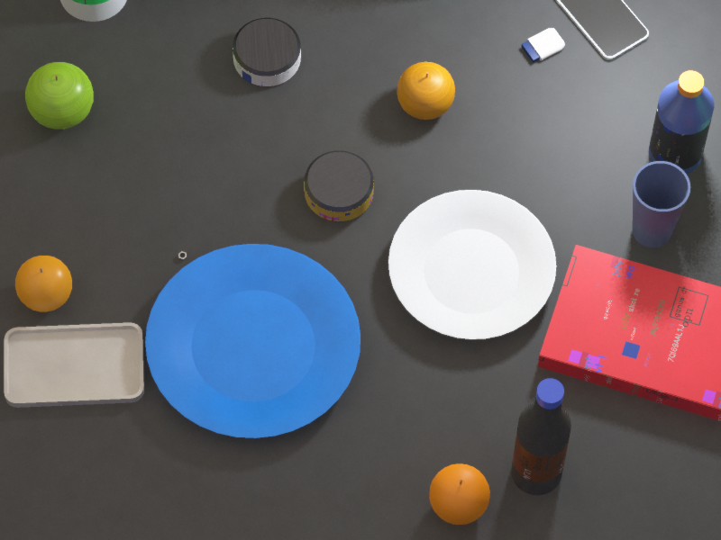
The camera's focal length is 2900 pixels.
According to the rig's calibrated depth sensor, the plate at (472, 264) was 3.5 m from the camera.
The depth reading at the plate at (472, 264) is 3.5 m.
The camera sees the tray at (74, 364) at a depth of 3.4 m.
